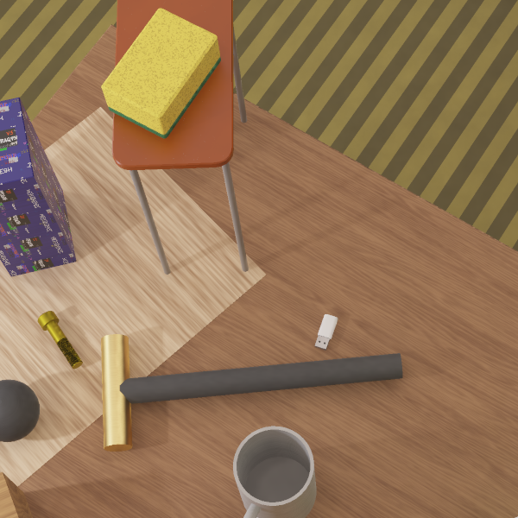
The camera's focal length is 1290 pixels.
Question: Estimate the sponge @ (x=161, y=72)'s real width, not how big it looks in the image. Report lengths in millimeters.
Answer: 66

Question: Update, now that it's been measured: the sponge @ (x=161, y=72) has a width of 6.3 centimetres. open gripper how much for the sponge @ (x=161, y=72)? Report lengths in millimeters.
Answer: 63

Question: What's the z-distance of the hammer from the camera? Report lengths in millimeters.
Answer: 1194

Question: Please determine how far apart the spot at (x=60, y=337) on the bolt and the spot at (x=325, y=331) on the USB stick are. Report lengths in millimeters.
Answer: 251

